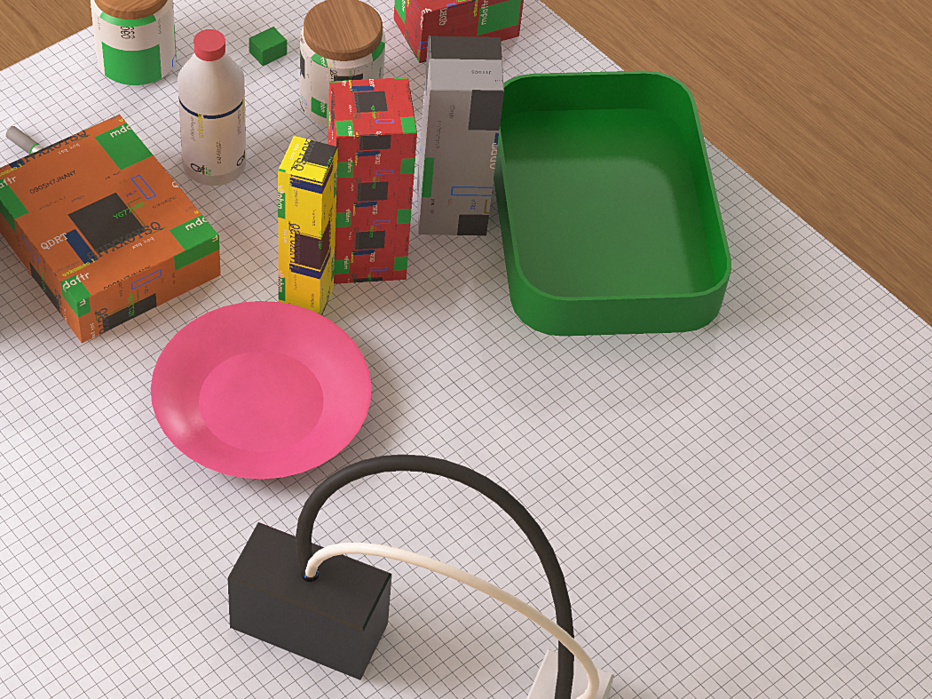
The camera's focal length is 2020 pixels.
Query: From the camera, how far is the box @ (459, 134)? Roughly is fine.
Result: 187 cm.
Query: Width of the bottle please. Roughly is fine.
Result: 6 cm.
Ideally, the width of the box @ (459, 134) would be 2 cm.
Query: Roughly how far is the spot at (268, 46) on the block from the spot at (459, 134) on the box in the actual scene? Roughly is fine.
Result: 32 cm.
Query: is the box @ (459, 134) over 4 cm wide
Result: Yes.
